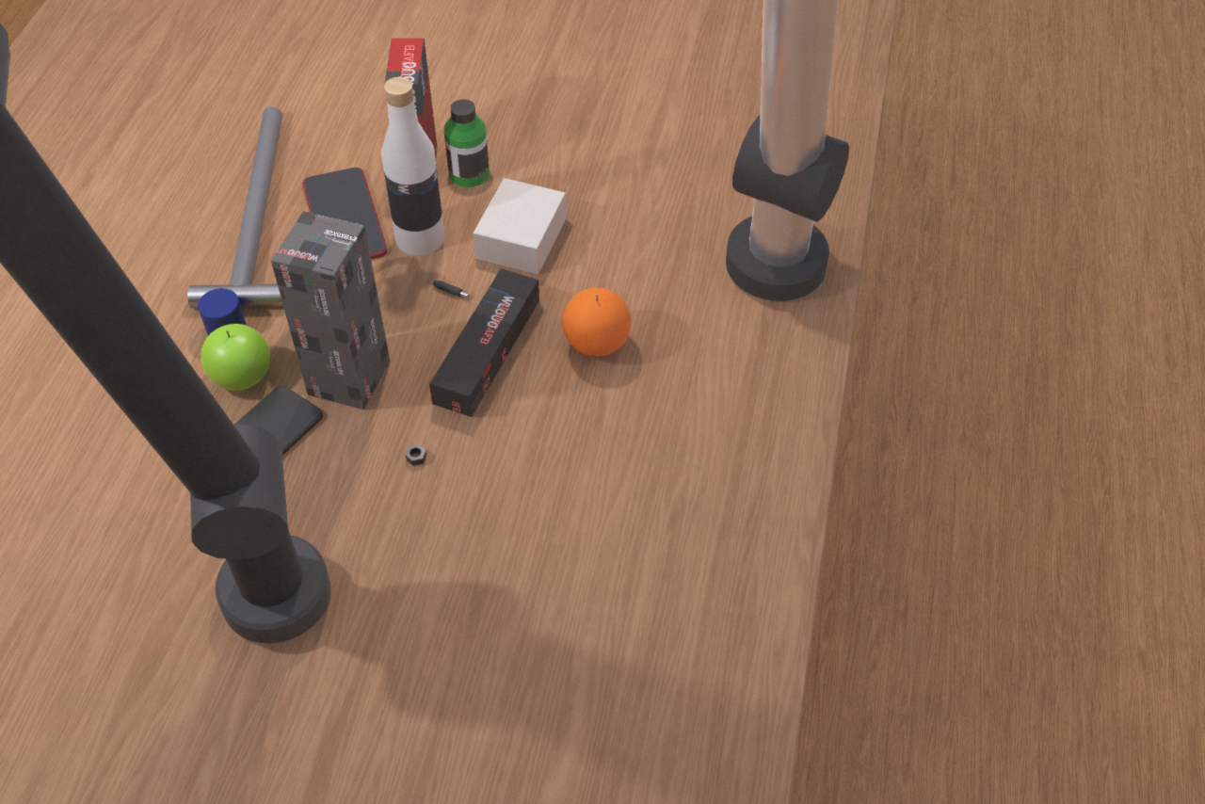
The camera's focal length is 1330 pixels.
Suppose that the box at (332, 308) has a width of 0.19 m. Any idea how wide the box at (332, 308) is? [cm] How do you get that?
Real span ≈ 19.0 cm, as given
Answer: 19.0 cm
